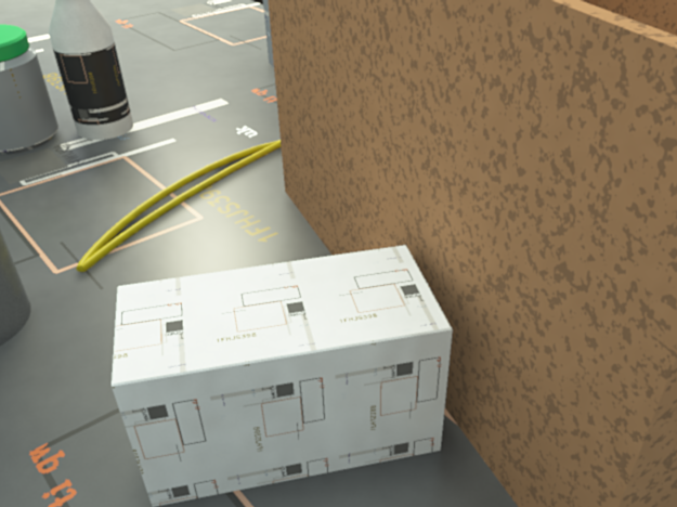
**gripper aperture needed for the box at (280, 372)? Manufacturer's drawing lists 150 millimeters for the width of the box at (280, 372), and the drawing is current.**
According to the information above, 150 millimeters.

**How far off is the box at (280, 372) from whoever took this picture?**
The camera is 300 millimeters from the box at (280, 372).

